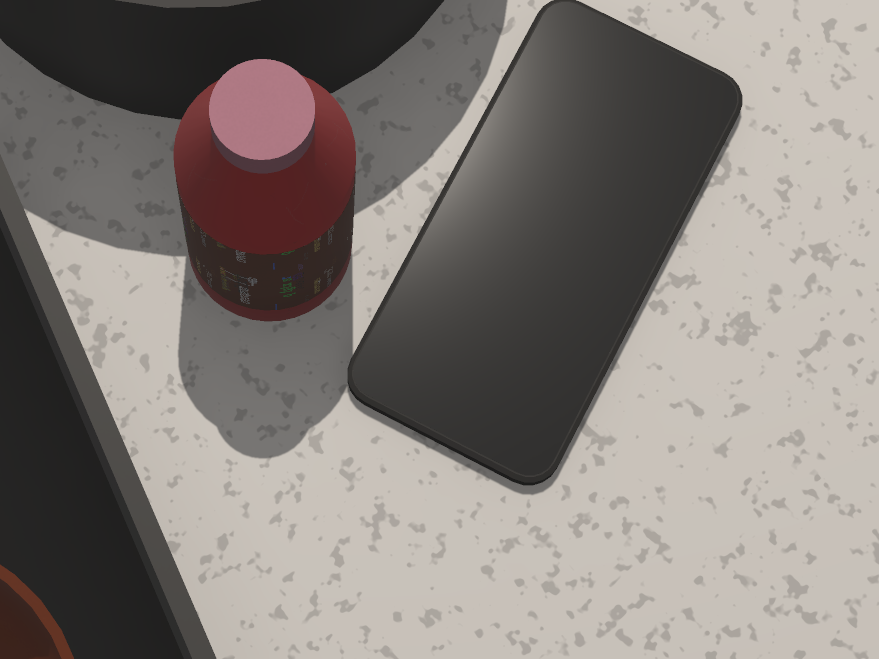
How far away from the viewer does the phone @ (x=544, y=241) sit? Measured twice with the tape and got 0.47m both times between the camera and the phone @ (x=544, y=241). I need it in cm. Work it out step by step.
Depth ≈ 47.0 cm (as stated)
No estimate is needed, so the answer is 47.0 cm.
